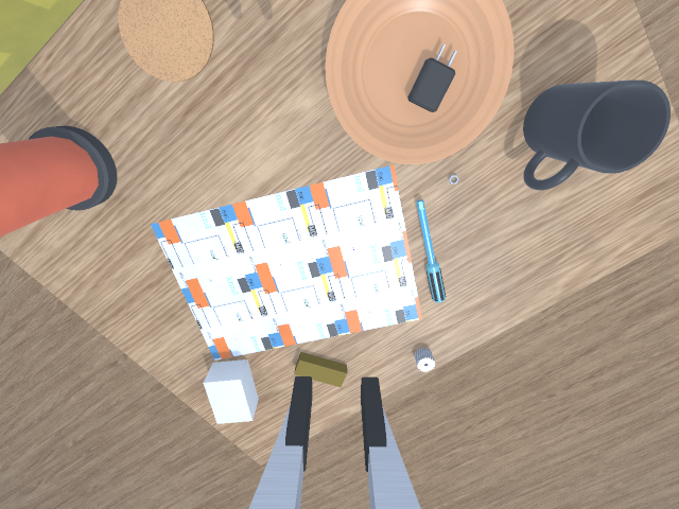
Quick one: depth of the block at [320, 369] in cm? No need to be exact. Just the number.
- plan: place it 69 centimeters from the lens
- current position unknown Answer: 50
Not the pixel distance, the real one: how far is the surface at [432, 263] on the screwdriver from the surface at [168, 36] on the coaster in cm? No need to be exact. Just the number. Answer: 37
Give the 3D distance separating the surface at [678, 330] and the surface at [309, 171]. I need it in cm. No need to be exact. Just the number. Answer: 154
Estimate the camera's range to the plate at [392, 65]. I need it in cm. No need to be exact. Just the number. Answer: 37
